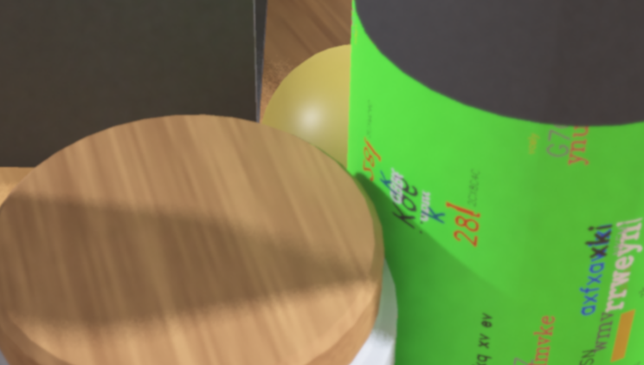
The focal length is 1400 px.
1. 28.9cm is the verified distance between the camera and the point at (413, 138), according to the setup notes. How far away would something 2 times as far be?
57.8cm
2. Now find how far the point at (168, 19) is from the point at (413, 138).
roughly 18cm
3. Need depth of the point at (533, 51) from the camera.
roughly 26cm
